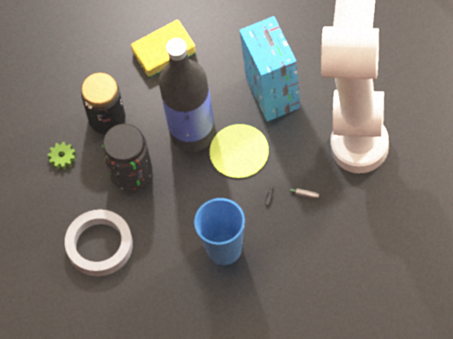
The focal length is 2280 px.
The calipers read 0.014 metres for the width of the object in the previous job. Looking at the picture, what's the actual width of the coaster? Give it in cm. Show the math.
Distance from the camera ~ 373.2 cm
Edge pixels: (210, 151), (268, 151)
Apparent size = 268 - 210 = 58 px
Real size = distance from the camera * apparent size / focal length = 373.2 * 58 / 2280 = 9.5 cm
